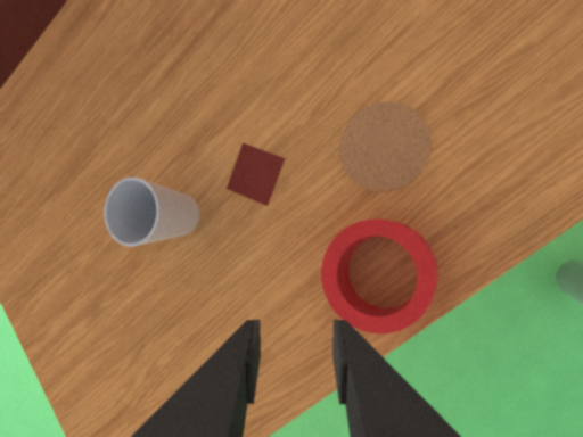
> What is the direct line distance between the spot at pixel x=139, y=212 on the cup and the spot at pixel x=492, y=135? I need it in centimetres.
Around 39.6 cm, point to point.
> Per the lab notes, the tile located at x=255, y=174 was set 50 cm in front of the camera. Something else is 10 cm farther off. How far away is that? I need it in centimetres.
Going by the figure you gave, it's 60 cm.
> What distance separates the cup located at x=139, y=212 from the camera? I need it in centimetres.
Depth: 50.8 cm.
